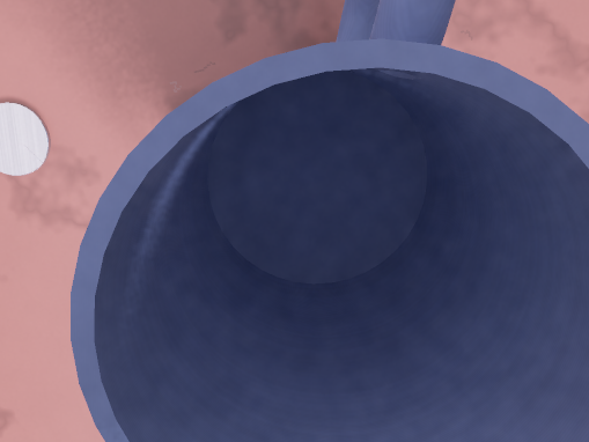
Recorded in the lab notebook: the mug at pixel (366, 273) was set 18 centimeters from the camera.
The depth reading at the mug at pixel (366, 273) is 18 centimeters.
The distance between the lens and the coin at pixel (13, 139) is 17 centimeters.
